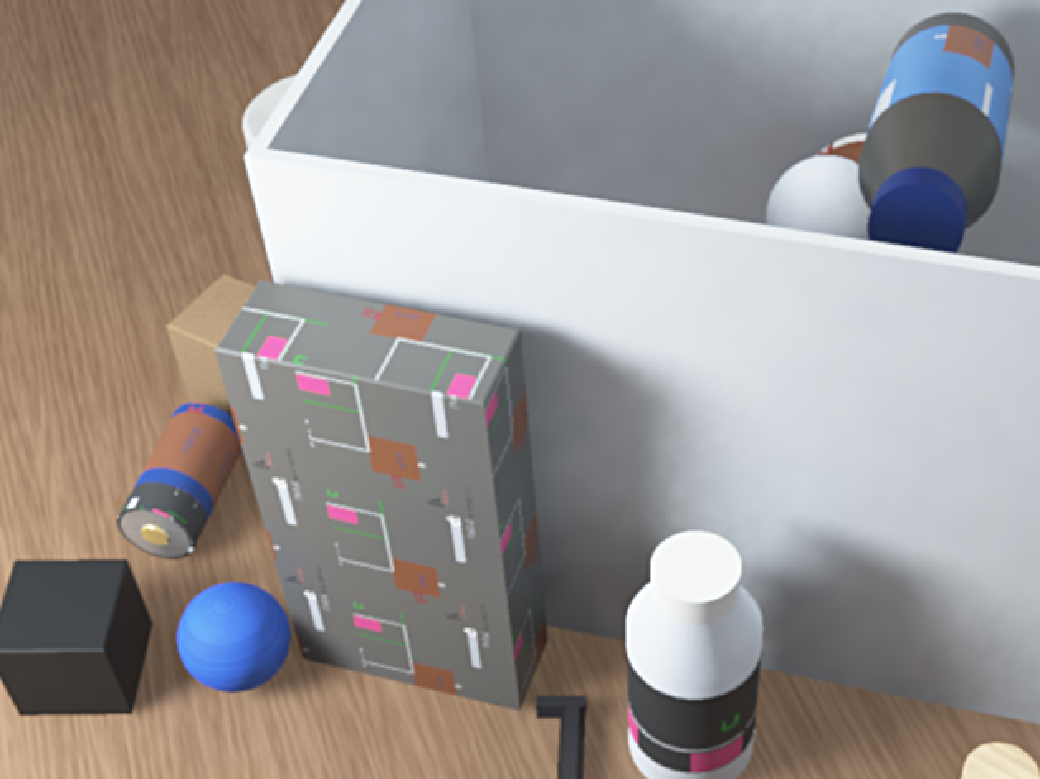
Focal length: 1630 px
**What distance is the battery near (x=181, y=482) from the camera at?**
About 0.675 m

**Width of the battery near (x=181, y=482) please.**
About 0.032 m

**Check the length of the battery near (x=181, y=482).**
About 0.068 m

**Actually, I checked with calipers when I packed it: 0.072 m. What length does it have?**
0.072 m

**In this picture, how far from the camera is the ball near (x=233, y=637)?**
About 0.648 m

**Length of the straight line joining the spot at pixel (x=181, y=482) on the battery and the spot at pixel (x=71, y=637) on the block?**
About 0.097 m

